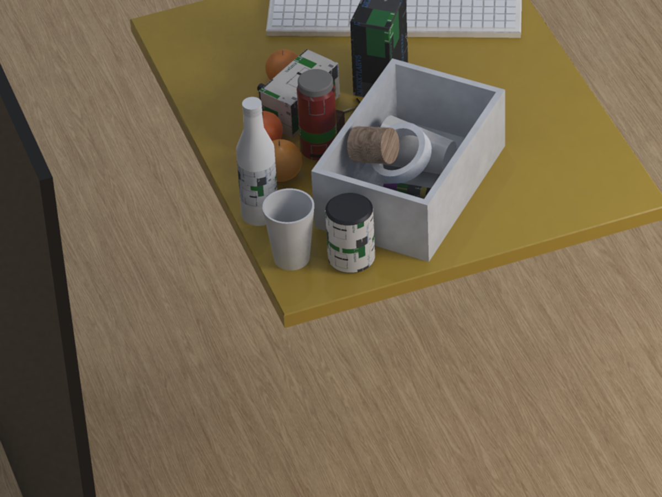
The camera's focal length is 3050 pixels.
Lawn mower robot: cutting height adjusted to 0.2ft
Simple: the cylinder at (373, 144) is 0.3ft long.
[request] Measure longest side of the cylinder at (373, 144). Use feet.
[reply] 0.3ft.
